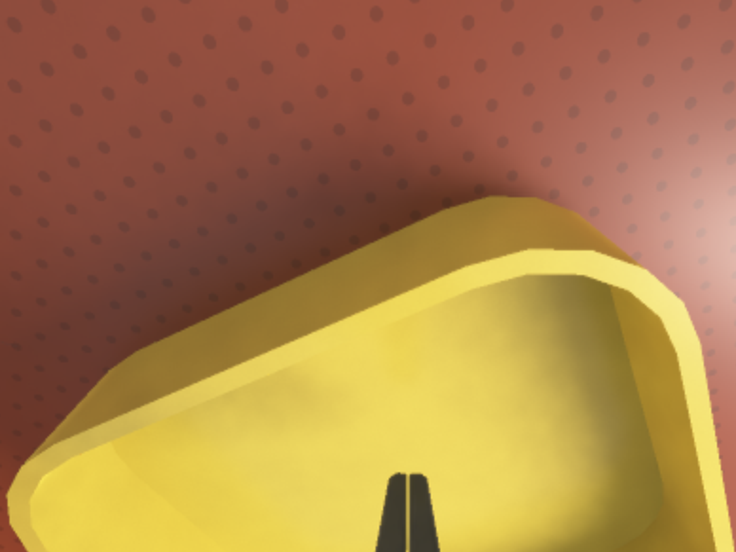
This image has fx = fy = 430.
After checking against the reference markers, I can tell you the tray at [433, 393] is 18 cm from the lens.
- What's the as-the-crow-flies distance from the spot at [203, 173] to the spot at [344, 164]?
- ~4.6 cm
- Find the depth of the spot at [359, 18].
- ~12.7 cm
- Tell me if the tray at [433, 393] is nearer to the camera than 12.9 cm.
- No
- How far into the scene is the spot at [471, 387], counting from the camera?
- ~17.8 cm
